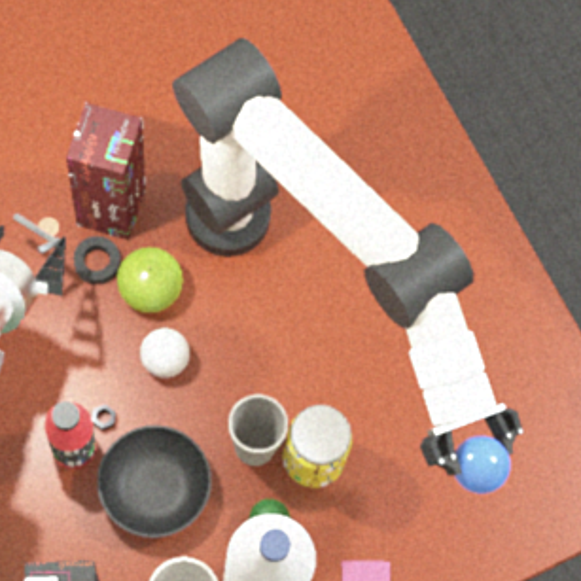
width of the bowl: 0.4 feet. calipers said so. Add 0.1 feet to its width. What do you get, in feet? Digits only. 0.5
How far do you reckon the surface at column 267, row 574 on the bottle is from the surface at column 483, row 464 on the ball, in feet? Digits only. 0.8
